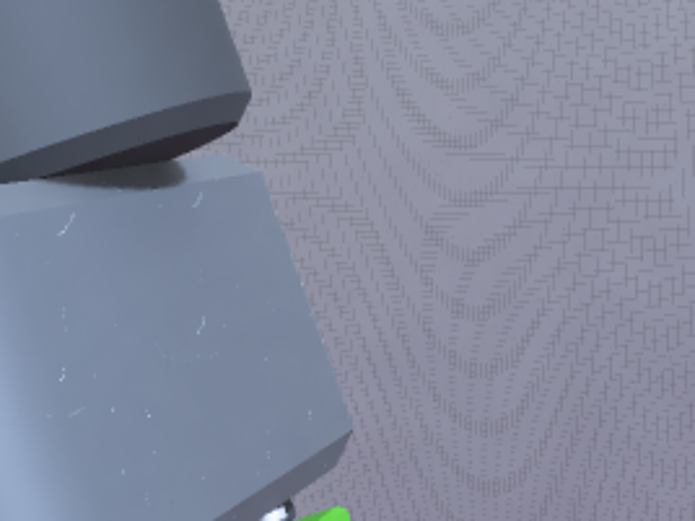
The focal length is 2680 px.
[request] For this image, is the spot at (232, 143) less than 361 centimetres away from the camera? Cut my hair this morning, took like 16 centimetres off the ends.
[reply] Nope
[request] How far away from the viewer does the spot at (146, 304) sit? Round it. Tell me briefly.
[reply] Looks like 32 centimetres.
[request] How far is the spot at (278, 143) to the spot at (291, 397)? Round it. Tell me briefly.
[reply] About 389 centimetres, straight-line.
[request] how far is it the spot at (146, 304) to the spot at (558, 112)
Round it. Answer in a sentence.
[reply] I'd say 359 centimetres.
